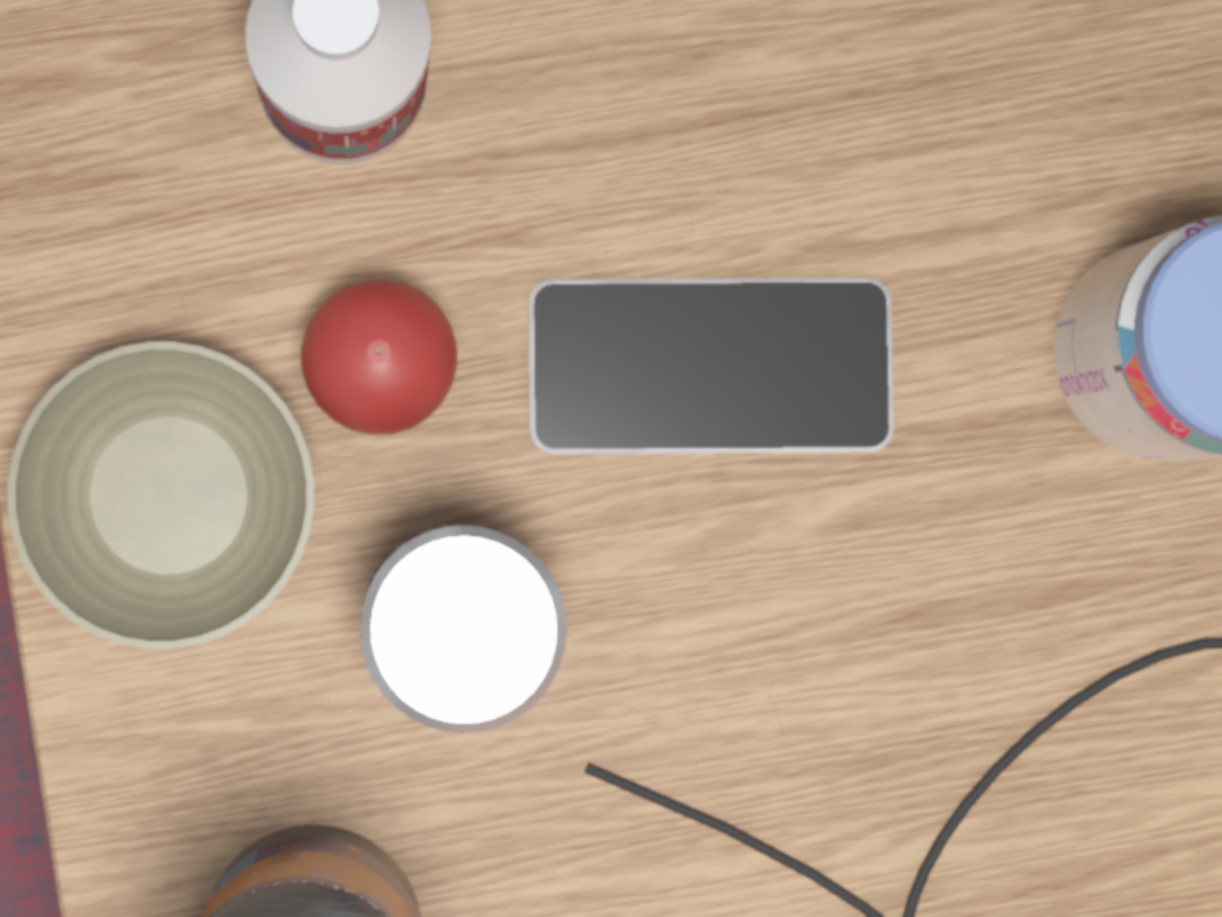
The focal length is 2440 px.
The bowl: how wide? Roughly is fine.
About 12 cm
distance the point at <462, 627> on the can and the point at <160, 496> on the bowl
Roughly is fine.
About 17 cm
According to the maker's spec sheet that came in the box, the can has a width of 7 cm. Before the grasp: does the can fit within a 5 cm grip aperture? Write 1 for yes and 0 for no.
0
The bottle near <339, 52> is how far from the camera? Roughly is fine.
About 82 cm
